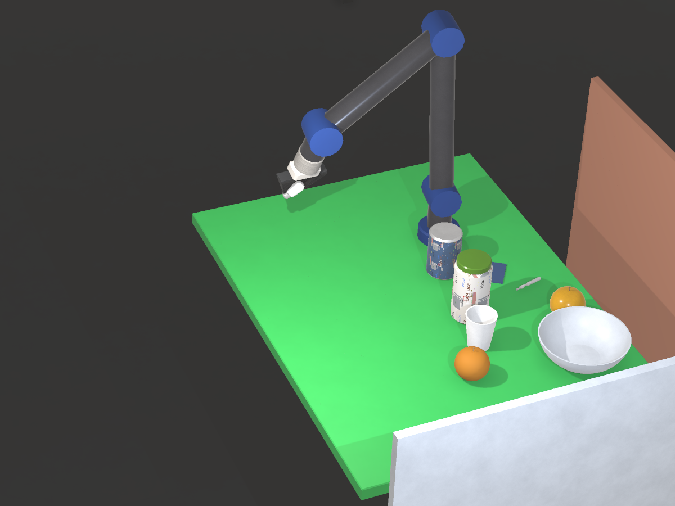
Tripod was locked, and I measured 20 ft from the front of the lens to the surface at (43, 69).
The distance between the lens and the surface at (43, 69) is 20 ft.
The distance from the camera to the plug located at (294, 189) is 13 ft.
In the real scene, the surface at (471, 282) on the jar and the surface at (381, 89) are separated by 1.5 ft, point to point.
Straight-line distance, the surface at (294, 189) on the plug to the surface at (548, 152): 6.5 ft.
